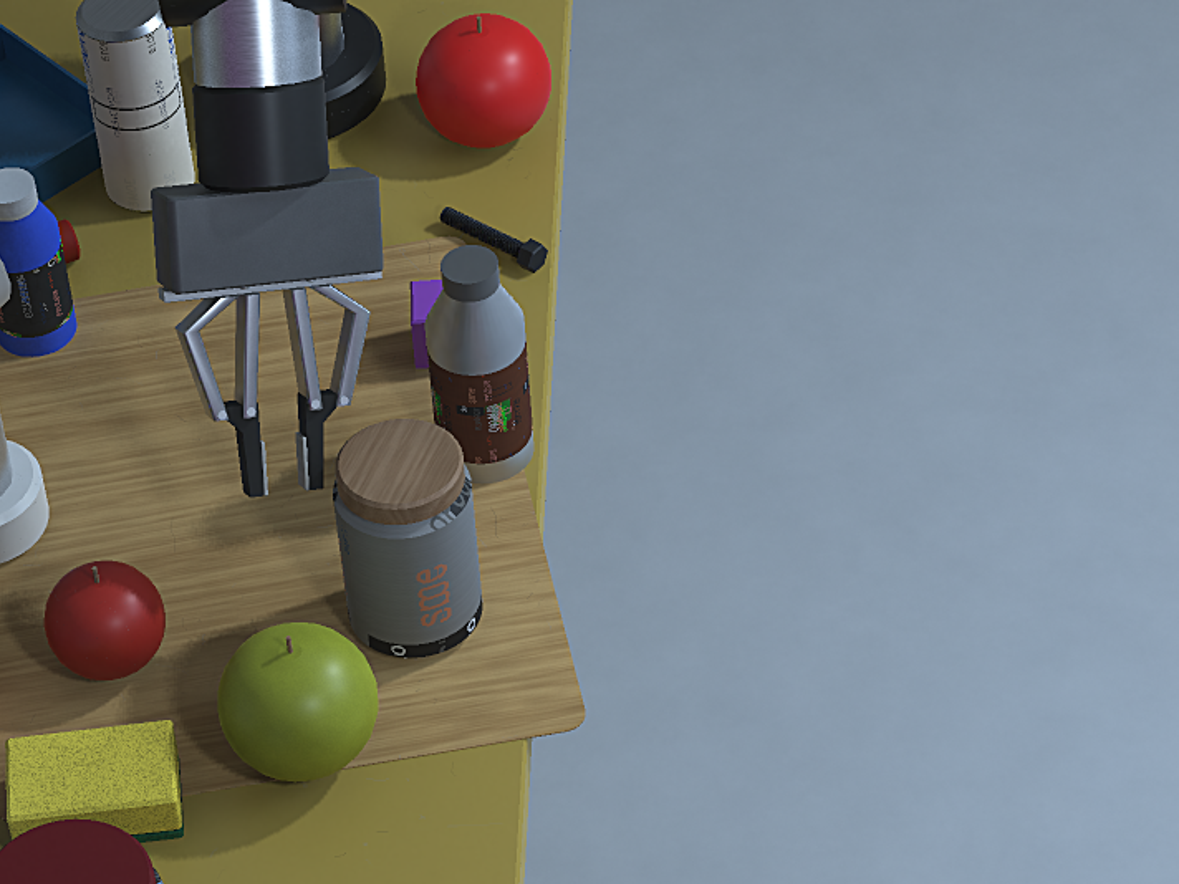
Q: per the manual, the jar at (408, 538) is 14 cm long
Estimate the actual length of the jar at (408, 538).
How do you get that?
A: Physical span: about 14.0 cm, as given
No estimate is needed, so the answer is 14.0 cm.
